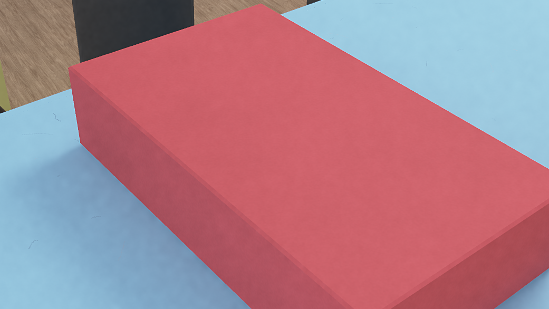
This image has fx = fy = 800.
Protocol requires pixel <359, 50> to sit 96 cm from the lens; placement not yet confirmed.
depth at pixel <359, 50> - 34 cm
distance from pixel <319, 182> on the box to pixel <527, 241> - 6 cm
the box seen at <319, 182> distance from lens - 22 cm
